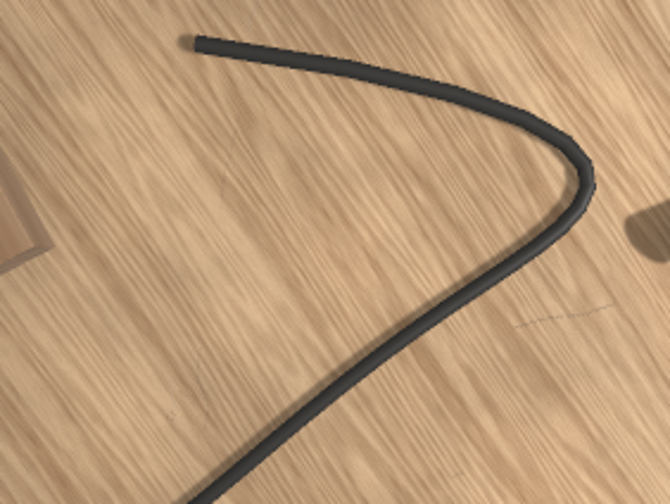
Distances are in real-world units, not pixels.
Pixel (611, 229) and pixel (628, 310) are 3 centimeters apart.
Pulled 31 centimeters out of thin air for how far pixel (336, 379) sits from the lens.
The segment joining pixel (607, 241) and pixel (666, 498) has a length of 10 centimeters.
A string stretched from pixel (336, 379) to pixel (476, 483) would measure 6 centimeters.
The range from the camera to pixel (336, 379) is 32 centimeters.
